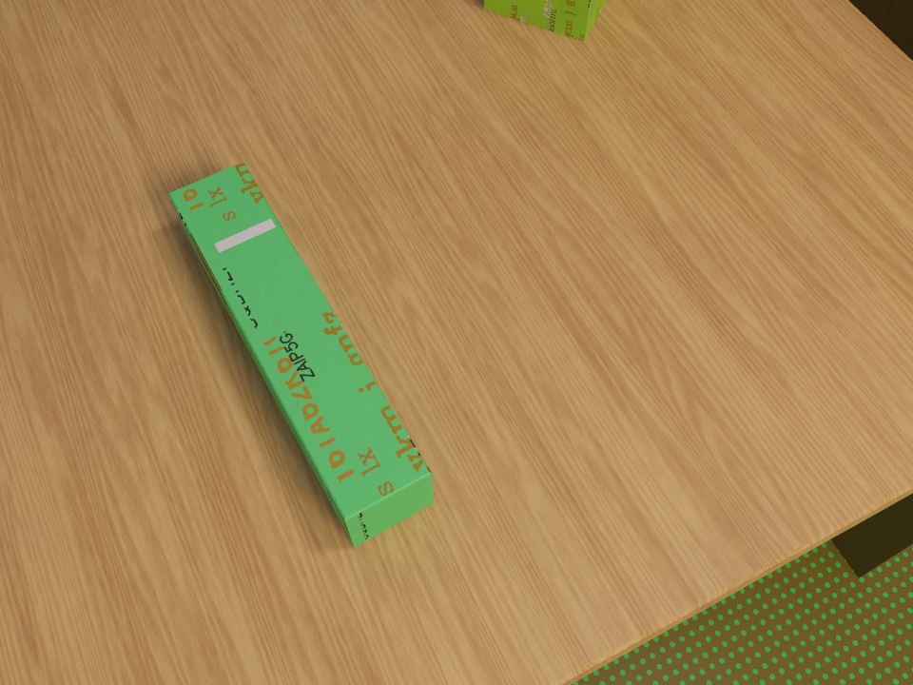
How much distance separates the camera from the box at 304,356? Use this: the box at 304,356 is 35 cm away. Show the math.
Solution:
Depth = 35.0 cm, as given
There's nothing to calculate: the depth is 35.0 cm.
